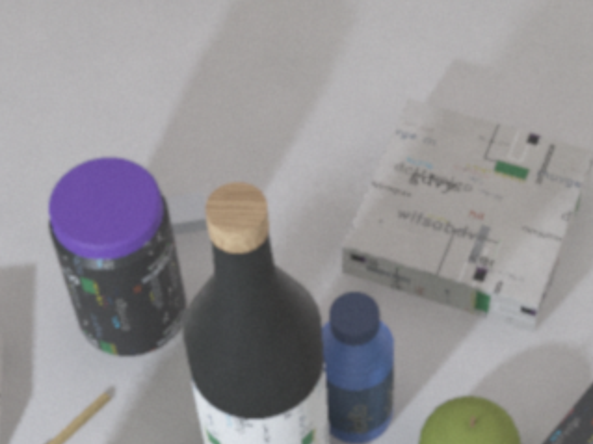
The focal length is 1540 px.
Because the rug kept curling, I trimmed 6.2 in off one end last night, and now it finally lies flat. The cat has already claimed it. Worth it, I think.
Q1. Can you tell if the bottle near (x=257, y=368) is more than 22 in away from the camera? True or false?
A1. true

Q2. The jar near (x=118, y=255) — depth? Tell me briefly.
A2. Depth: 37 in.

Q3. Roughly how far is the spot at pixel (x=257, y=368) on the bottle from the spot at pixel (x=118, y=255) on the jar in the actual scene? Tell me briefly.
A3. approx 7 in

